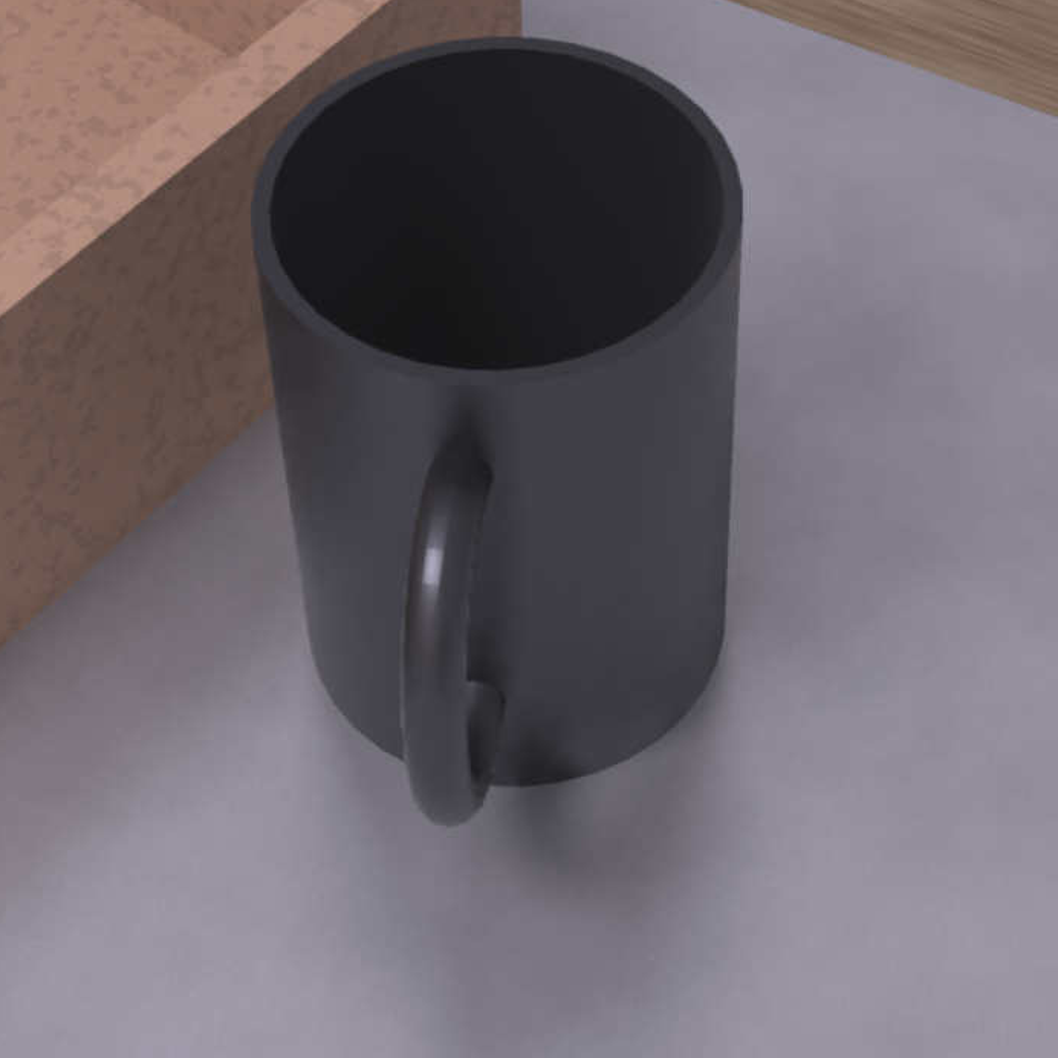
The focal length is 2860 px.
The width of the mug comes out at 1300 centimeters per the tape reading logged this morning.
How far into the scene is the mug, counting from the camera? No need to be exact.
44 centimeters

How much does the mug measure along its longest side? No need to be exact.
13 centimeters

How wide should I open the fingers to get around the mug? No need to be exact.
Roughly 7 centimeters. The 1300 centimeters figure must have the wrong number or unit.

